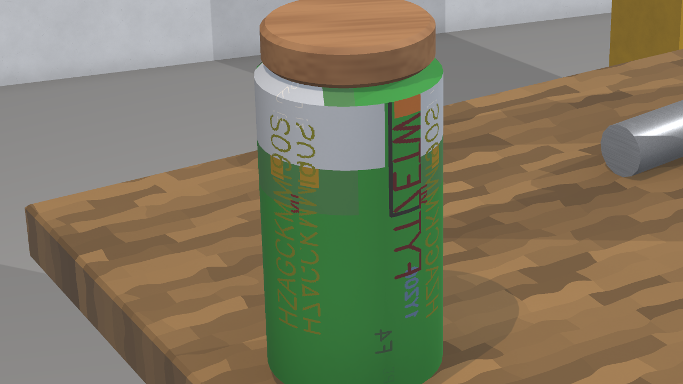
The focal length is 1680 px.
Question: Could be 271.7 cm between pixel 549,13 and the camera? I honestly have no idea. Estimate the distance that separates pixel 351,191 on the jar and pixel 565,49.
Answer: 269.3 cm

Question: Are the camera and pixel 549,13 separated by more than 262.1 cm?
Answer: Yes

